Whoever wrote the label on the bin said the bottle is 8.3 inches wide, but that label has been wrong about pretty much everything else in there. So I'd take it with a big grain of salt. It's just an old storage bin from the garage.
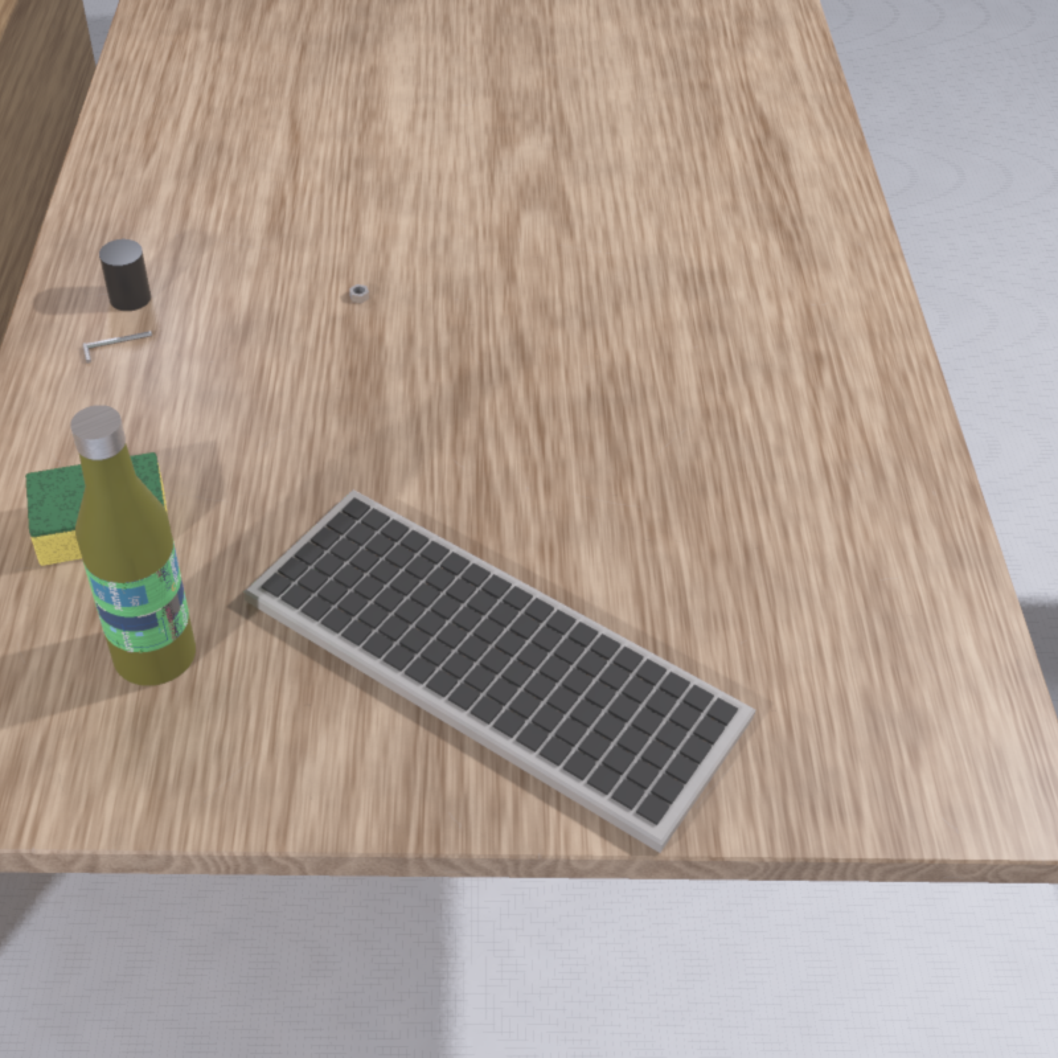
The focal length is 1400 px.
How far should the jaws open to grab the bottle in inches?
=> approximately 2.3 inches
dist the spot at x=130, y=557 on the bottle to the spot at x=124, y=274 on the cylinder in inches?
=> approximately 17 inches
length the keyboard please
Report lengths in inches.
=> approximately 14 inches
